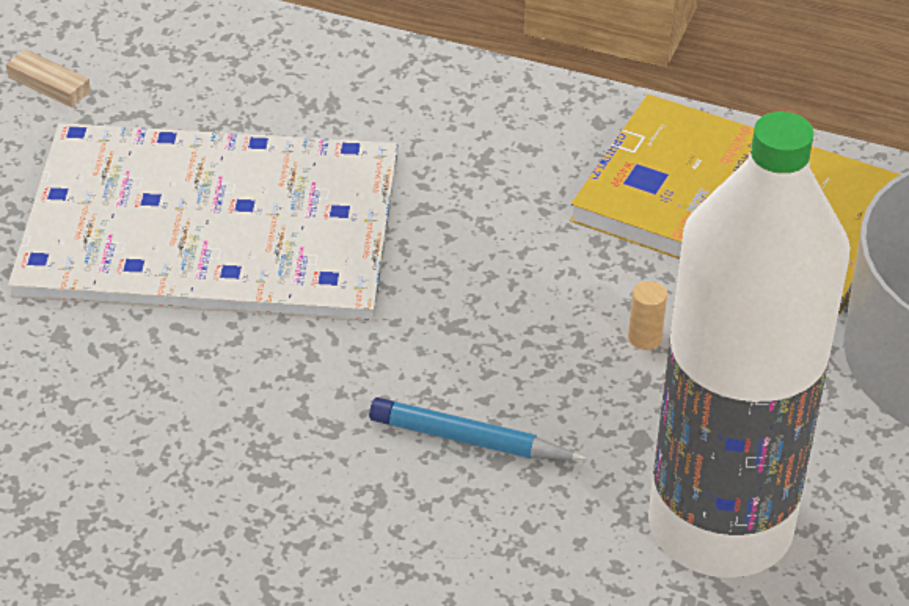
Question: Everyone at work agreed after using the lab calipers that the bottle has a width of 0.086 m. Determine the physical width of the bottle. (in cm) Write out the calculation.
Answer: Actual size = 8.6 cm (as stated)
Answer: 8.6 cm
